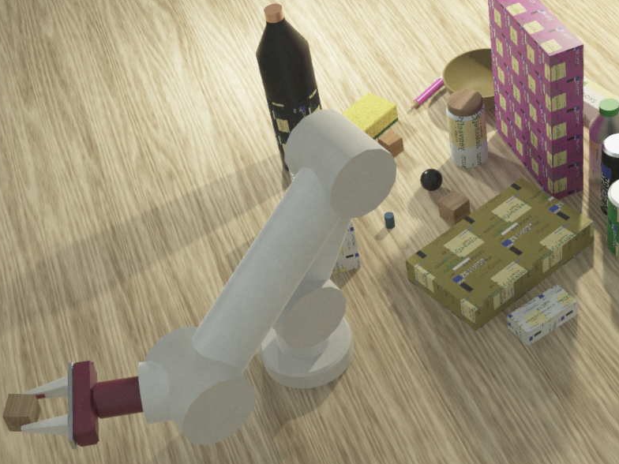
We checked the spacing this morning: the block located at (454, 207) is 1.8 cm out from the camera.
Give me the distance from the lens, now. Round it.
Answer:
Roughly 1.8 metres. The 1.8 cm figure must have the wrong number or unit.
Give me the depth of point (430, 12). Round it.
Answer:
approximately 2.2 metres
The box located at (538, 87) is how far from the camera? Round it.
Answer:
approximately 1.7 metres
